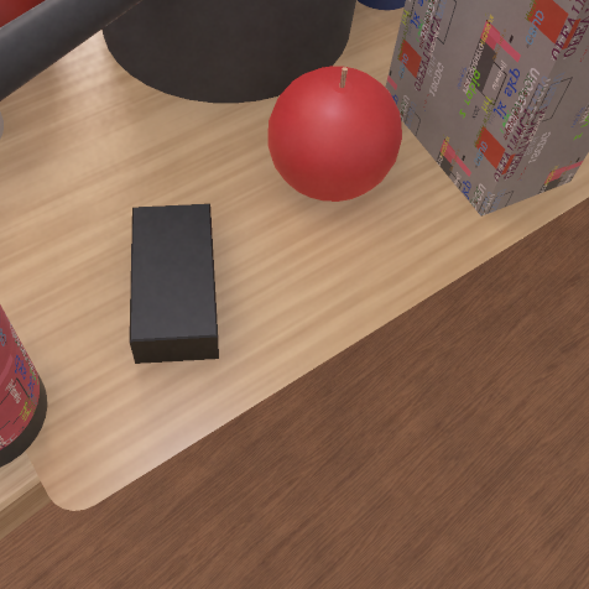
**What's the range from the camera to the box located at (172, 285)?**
The box located at (172, 285) sits about 0.312 meters away.

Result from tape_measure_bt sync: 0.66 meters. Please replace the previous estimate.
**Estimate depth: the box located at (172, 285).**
Depth: 0.66 meters.

